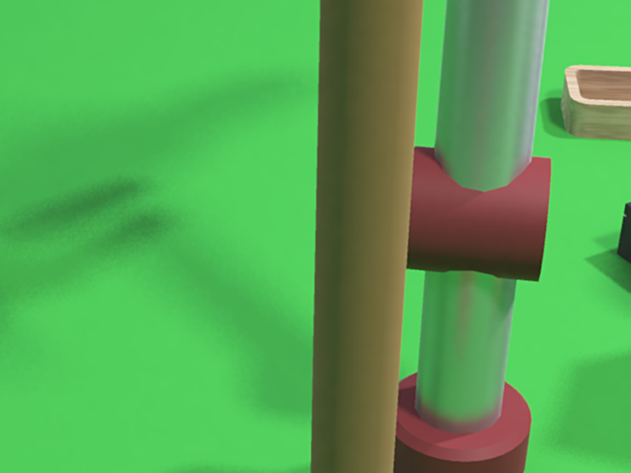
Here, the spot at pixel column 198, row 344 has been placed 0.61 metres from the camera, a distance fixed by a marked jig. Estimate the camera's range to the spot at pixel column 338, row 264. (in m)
0.272 metres
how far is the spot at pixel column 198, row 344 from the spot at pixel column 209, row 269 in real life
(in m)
0.062 metres
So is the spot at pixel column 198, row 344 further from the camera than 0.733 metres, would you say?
No
